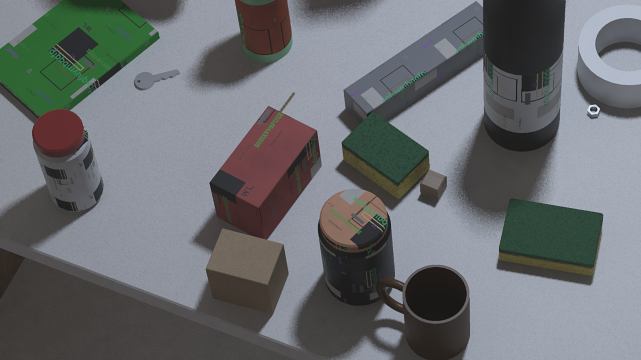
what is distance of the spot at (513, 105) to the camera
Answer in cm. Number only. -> 226
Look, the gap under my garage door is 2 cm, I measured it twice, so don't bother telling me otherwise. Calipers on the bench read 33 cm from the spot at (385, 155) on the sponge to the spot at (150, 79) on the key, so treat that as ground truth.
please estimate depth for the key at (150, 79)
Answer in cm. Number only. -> 253
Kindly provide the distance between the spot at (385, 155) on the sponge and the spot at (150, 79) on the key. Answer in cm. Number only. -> 33
